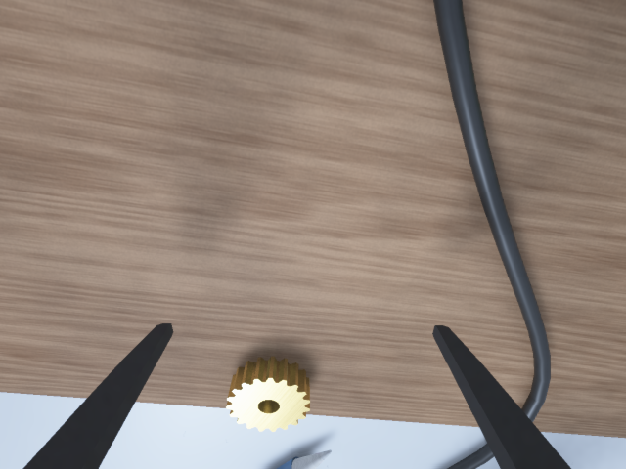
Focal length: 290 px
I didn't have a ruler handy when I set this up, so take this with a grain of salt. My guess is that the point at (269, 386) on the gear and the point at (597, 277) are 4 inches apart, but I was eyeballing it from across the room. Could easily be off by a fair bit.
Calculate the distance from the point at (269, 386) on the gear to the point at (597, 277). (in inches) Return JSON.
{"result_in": 5.4}
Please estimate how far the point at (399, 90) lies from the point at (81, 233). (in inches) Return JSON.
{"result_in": 4.4}
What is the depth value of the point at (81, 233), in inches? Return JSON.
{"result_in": 3.8}
